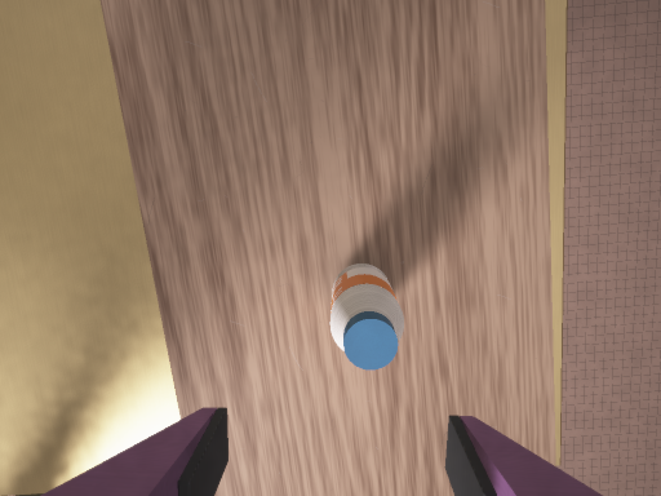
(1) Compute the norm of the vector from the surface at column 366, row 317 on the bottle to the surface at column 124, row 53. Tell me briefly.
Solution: About 0.262 metres.
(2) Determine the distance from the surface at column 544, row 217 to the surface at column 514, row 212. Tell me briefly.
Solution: About 0.023 metres.
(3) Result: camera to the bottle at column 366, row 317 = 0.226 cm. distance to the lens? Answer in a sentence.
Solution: It looks closer to 0.226 metres, so I'd double-check that 0.226 cm.
